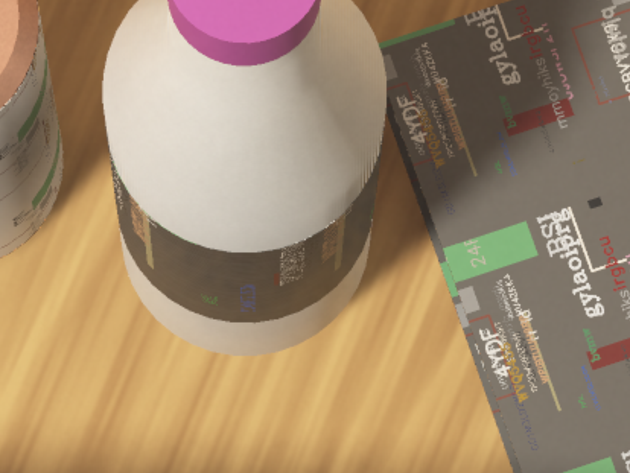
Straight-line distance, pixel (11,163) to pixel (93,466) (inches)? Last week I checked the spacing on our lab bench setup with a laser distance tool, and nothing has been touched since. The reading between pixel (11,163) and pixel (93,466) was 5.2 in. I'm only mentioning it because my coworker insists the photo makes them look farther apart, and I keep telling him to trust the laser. 5.2
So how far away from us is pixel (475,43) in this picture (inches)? 55.2
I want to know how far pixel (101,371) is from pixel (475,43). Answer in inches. 6.2
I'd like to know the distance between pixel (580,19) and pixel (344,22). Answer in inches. 8.3
